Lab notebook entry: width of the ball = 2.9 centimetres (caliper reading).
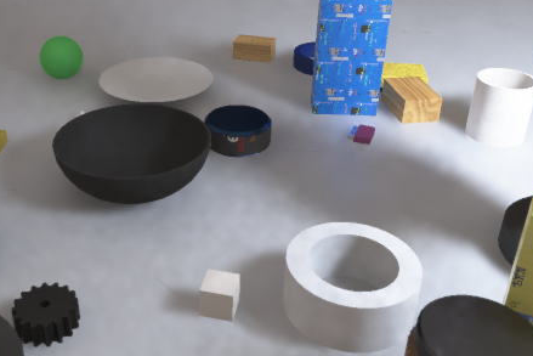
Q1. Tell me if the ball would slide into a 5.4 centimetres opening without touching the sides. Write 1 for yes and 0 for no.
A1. 1

